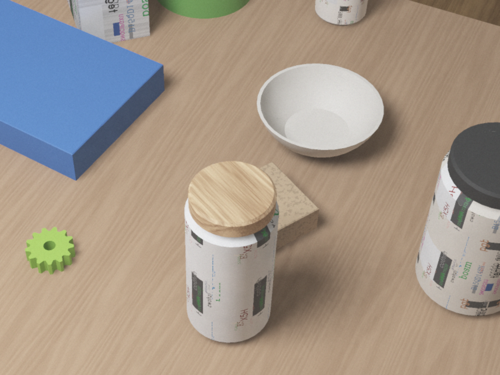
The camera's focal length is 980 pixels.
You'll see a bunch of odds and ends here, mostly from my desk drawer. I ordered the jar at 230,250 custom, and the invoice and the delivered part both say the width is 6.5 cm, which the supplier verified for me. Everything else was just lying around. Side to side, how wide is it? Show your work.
Actual size = 6.5 cm (given)
No estimate is needed, so the answer is 6.5 cm.
